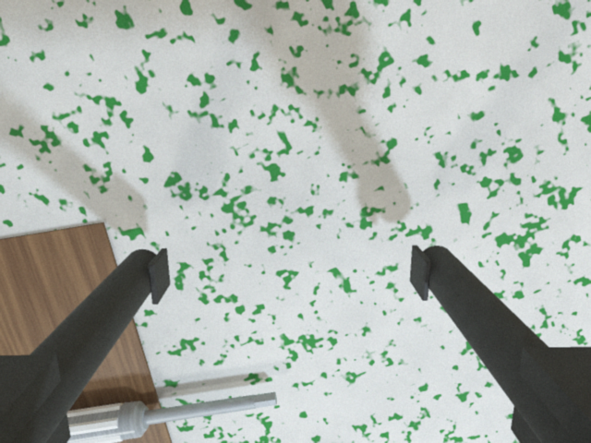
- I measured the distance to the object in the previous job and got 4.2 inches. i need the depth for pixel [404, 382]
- 8.5 inches from the camera.
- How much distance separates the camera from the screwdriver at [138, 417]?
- Maybe 7.9 inches.
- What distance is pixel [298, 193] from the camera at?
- It's 7.3 inches away.
